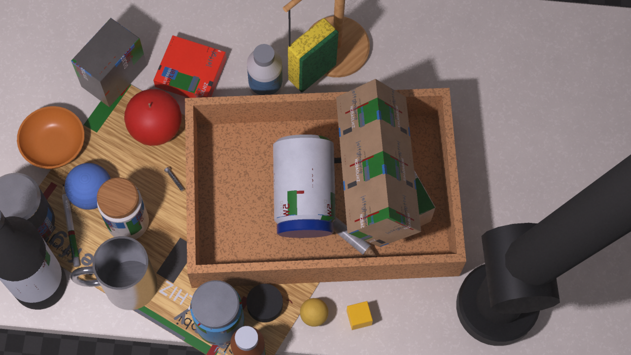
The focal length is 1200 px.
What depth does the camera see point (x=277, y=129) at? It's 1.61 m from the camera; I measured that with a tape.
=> Seen from the camera, point (x=277, y=129) lies at a depth of 1.61 m.
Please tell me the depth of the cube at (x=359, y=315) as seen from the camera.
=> The cube at (x=359, y=315) is at a depth of 1.5 m.
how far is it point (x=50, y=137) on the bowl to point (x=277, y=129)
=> The 3D distance between point (x=50, y=137) on the bowl and point (x=277, y=129) comes to 0.3 m.
